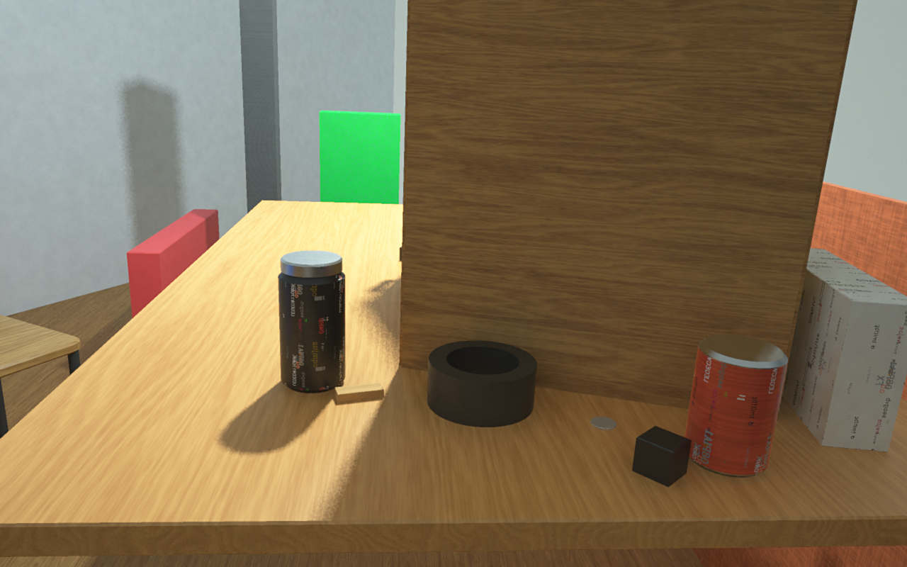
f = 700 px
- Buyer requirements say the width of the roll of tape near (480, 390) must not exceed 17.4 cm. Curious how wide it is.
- 10.7 cm.
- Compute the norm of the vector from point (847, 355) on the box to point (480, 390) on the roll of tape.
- 34.4 cm.
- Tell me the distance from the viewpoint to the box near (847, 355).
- 65.2 cm.
